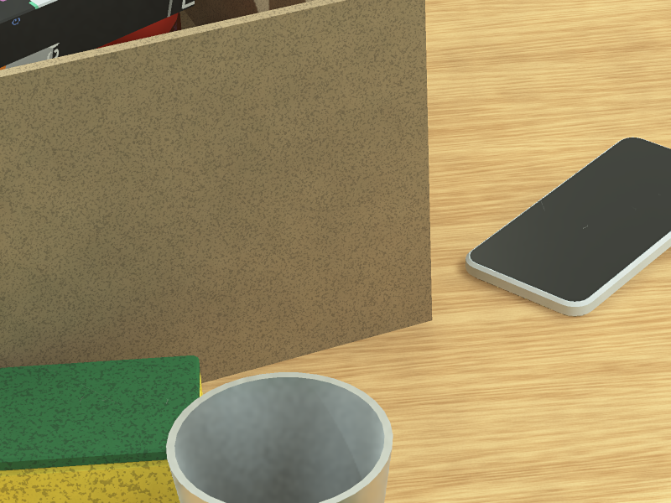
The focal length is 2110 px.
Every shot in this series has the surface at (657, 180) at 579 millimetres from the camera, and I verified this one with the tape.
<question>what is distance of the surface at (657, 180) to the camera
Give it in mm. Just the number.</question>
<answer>579</answer>
